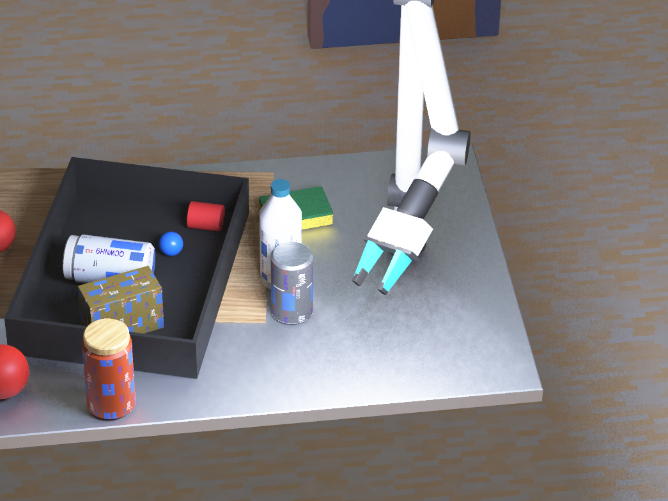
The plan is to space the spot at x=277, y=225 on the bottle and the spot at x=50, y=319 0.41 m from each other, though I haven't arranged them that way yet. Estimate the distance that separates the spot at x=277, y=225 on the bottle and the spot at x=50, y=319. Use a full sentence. In the real scene, the spot at x=277, y=225 on the bottle and the spot at x=50, y=319 are separated by 0.39 m, point to point.
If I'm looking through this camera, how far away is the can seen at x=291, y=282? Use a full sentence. The can seen at x=291, y=282 is at a depth of 3.57 m.
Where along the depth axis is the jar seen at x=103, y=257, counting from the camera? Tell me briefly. The jar seen at x=103, y=257 sits 3.64 m from the camera.
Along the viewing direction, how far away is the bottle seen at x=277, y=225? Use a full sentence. The bottle seen at x=277, y=225 has a depth from the camera of 3.6 m.
